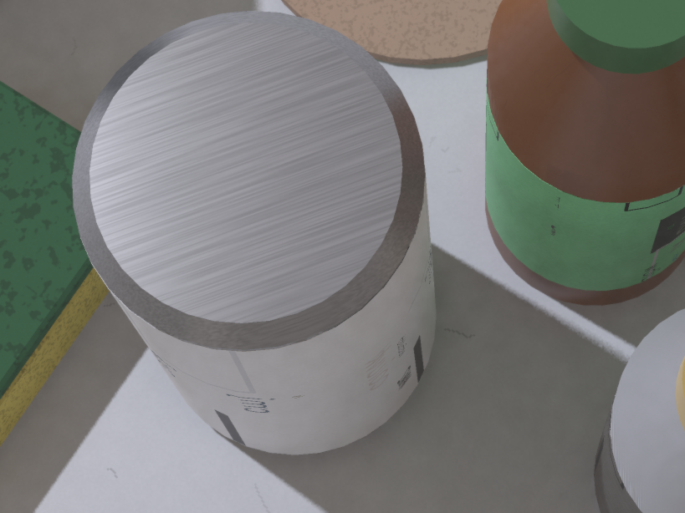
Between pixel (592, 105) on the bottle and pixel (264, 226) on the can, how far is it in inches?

2.5 inches.

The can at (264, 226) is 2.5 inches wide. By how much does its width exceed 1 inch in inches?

1.5 inches.

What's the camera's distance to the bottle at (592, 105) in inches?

15 inches.

